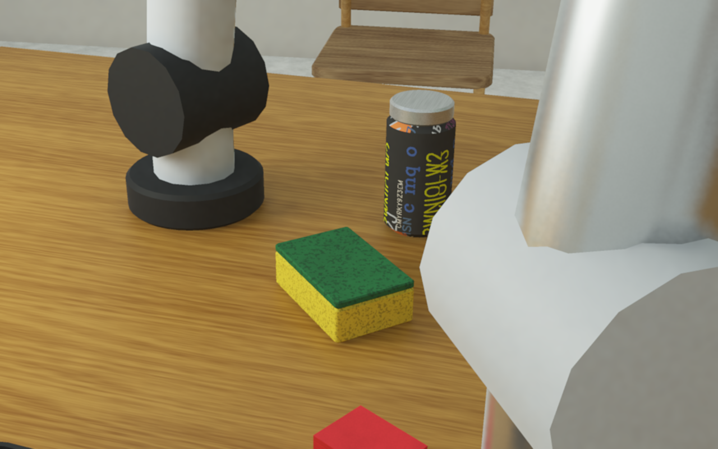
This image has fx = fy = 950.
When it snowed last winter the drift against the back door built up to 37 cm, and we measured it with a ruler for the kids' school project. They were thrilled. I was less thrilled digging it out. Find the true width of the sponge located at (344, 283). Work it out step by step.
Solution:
Depth ≈ 73.9 cm
Edge pixels: (309, 315), (376, 250)
Size in the image = sqrt((376 - 309)^2 + (315 - 250)^2) = 93 px
True size = depth * size in the image / focal length = 73.9 * 93 / 950 = 7.2 cm
